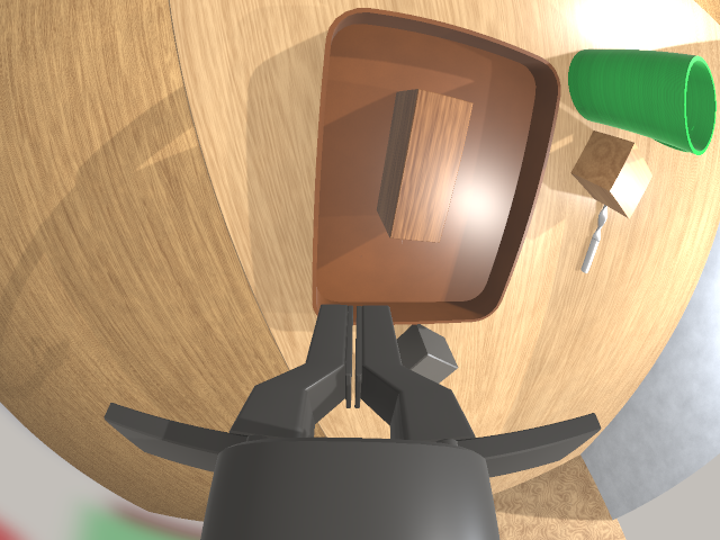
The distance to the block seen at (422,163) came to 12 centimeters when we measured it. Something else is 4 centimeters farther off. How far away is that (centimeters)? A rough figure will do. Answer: 16 centimeters
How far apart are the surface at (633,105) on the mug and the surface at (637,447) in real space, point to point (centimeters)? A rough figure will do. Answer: 83 centimeters
